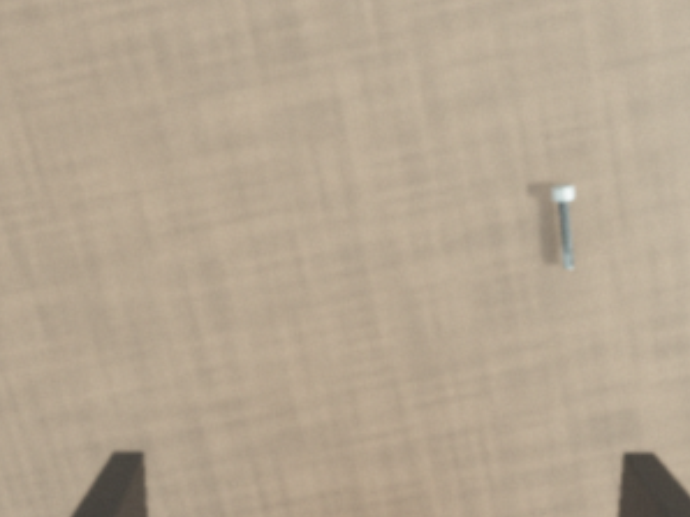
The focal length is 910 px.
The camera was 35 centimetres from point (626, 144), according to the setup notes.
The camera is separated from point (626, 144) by 35 centimetres.
